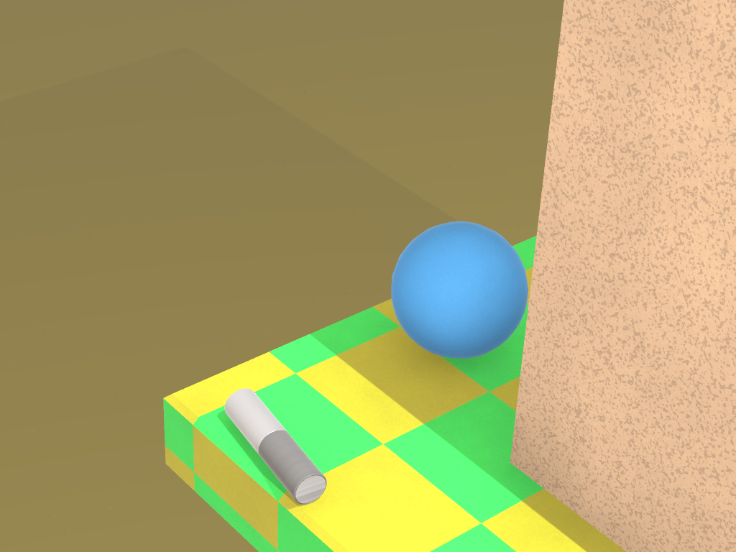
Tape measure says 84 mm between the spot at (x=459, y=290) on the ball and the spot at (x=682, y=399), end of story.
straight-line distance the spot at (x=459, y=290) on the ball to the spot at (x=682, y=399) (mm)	84
